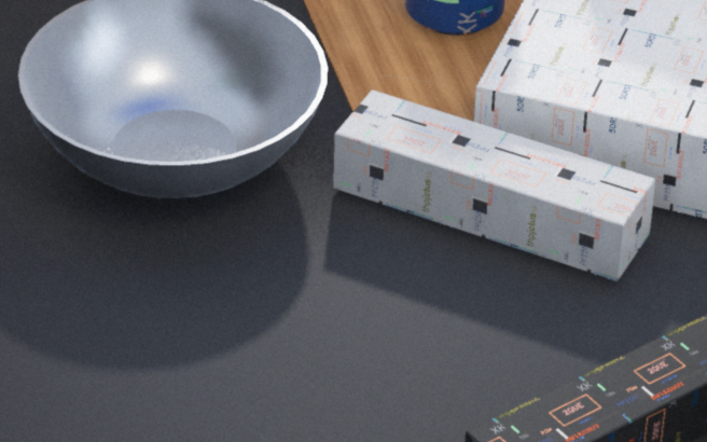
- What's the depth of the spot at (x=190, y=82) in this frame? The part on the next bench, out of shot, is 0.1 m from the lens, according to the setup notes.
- approx. 1.85 m
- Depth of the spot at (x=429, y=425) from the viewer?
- approx. 1.63 m
